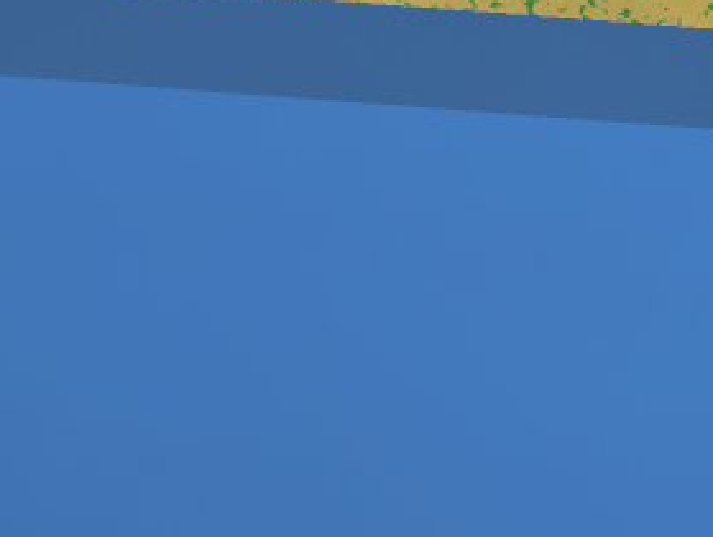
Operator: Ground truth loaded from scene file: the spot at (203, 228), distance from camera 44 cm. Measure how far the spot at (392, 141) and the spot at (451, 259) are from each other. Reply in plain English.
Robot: 3.2 cm
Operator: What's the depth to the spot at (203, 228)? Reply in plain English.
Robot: 44 cm from the camera.
